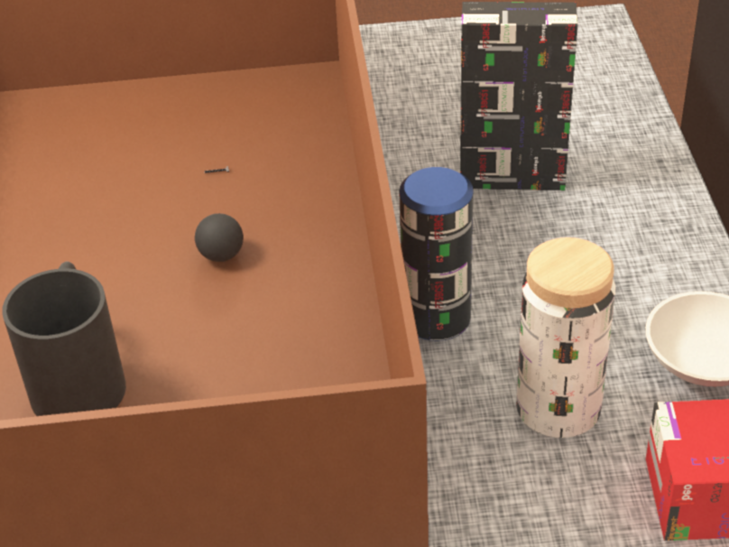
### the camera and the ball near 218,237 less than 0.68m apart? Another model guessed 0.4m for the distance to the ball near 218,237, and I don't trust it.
no

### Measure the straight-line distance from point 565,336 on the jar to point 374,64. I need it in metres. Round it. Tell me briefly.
Roughly 0.52m in a straight line.

